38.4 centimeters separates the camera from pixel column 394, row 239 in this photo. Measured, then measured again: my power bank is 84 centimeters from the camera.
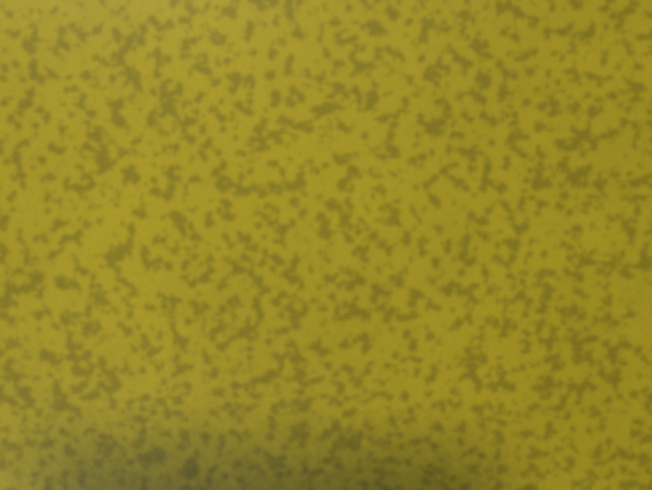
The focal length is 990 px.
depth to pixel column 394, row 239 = 38.4 centimeters.
